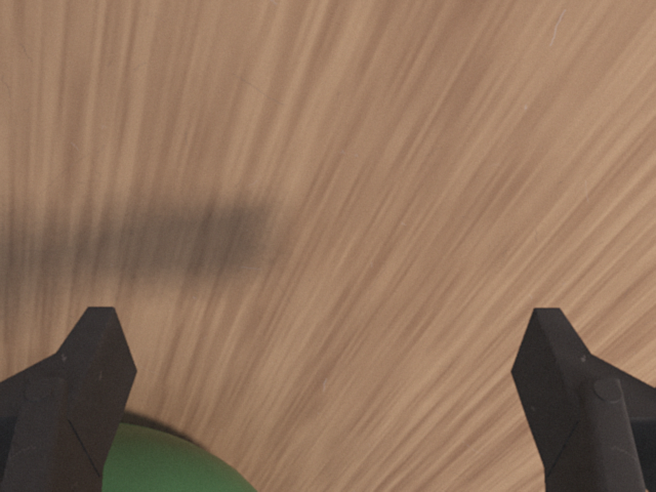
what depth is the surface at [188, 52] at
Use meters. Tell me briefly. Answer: About 0.139 m.
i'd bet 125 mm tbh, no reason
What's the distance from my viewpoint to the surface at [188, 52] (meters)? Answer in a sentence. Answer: It's roughly 0.139 m from the lens.
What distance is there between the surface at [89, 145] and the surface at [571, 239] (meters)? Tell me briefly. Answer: Around 0.155 m.
